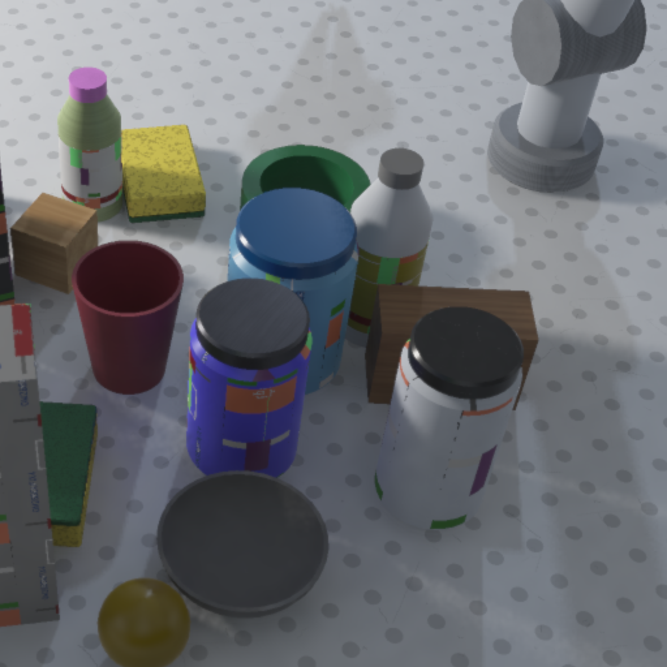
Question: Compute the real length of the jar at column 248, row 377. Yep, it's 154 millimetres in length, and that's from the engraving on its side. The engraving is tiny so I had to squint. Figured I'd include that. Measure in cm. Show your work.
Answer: Real span ≈ 15.4 cm (given)
Answer: 15.4 cm
